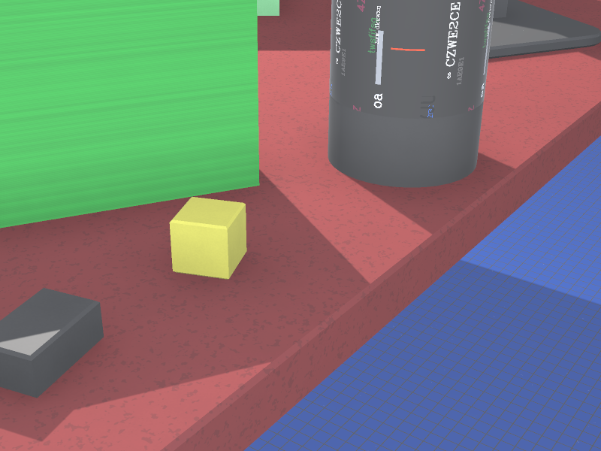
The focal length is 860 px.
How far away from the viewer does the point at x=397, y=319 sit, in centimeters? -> About 150.6 cm
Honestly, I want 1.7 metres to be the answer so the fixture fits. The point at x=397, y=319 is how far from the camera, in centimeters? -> About 150.6 cm
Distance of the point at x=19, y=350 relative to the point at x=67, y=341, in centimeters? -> About 2 cm
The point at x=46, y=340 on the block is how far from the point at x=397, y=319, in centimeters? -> About 123.1 cm
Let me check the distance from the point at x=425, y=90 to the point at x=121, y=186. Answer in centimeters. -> About 16.5 cm
